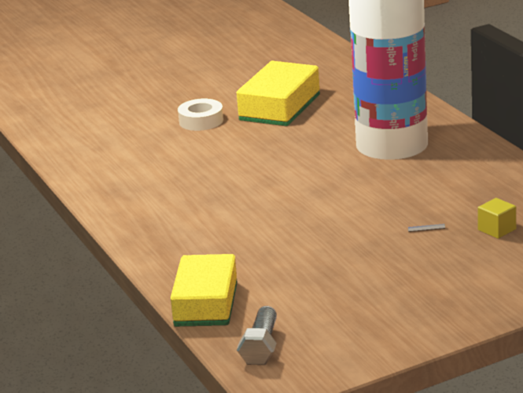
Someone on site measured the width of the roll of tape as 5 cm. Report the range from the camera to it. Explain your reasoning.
True size ≈ 5.0 cm (from the question)
Edge pixels: (178, 116), (222, 112)
Apparent size = √((222 − 178)² + (116 − 112)²) = 44 px
Focal length ≈ 1540 px
Distance from the camera = focal length × true size ÷ apparent size = 1540 × 5.0 ÷ 44 = 175.0 cm
